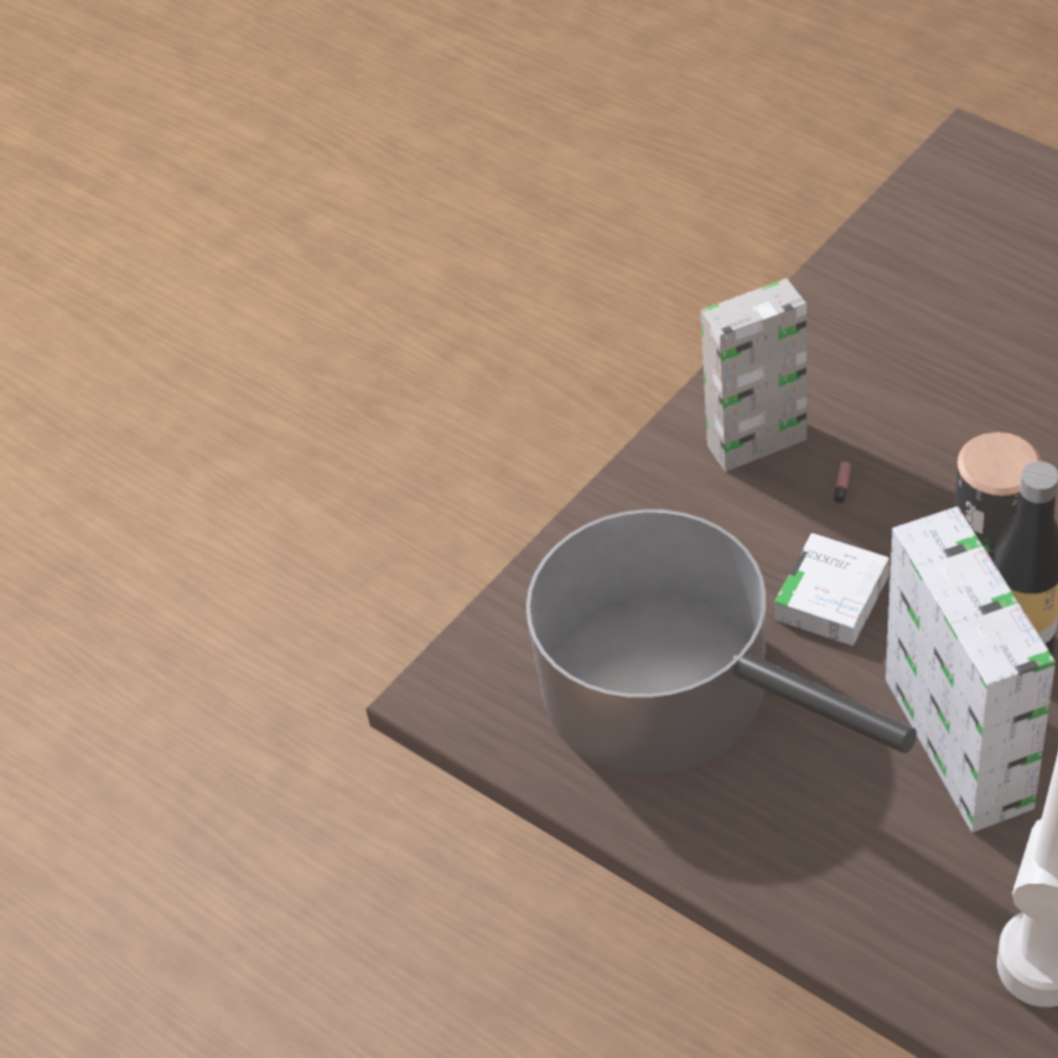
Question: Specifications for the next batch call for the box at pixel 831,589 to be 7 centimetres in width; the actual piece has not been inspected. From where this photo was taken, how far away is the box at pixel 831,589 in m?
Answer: 1.97m

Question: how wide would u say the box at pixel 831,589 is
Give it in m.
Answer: 0.08m

